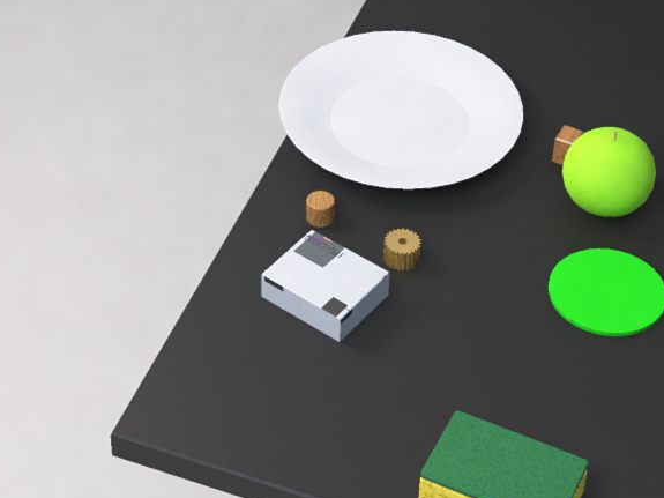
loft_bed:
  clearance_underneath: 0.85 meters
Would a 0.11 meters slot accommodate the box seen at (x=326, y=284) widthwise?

Yes.

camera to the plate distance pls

1.8 meters.

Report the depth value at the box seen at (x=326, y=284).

1.59 meters.

